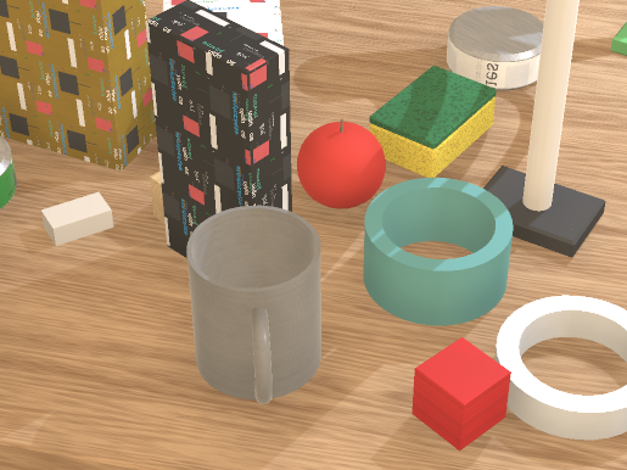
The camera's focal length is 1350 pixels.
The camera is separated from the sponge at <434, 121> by 1.01 m.
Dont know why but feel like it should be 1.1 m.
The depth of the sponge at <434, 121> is 1.01 m.
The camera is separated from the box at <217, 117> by 0.83 m.
